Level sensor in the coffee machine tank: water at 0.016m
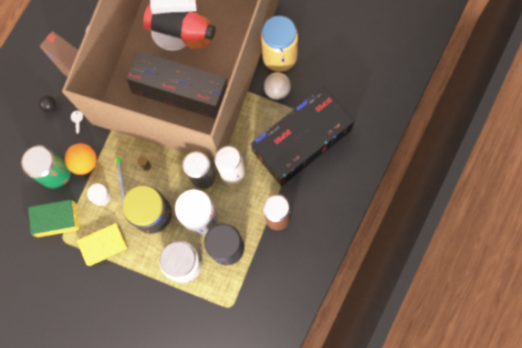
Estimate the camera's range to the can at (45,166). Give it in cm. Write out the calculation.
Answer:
True span ≈ 6.3 cm
Edges: (37, 180), (55, 153)
Apparent span = √((55 − 37)² + (180 − 153)²) = 32 px
Focal length ≈ 740 px
Depth = focal length × true span ÷ apparent span = 740 × 6.3 ÷ 32 = 145.7 cm
